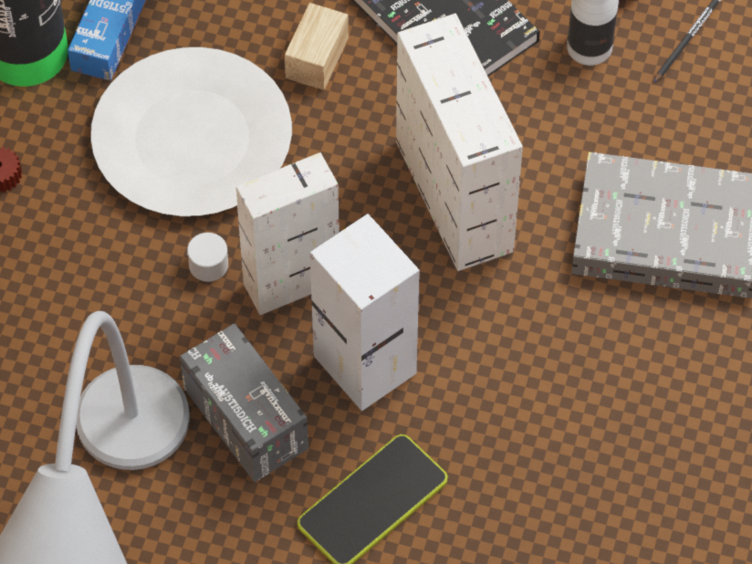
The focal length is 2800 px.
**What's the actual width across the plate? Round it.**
0.2 m

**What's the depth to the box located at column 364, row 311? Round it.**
2.5 m

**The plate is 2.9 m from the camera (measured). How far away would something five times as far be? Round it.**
14.5 m

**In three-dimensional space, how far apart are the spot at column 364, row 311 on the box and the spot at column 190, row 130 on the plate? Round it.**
0.4 m

